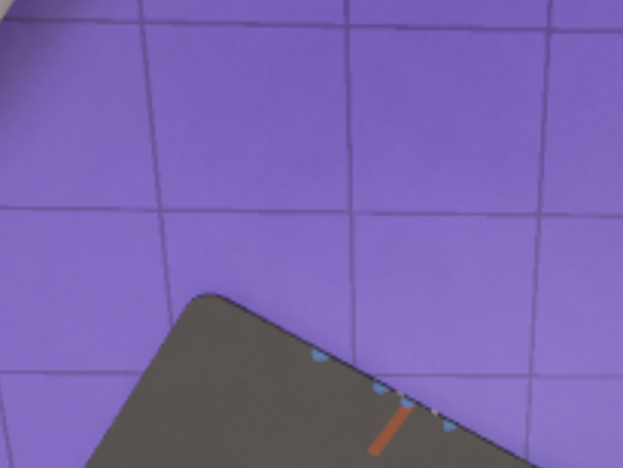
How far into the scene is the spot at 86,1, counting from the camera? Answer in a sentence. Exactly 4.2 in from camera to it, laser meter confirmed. Measured from the camera, the spot at 86,1 is 4.2 in away.
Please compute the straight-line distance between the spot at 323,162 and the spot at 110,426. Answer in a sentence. The vector from the spot at 323,162 to the spot at 110,426 has a length of 1.6 in.
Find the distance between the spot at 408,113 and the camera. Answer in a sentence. The spot at 408,113 sits 4.2 in from the camera.
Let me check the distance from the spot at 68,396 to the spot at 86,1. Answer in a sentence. The segment joining the spot at 68,396 and the spot at 86,1 has a length of 1.7 in.
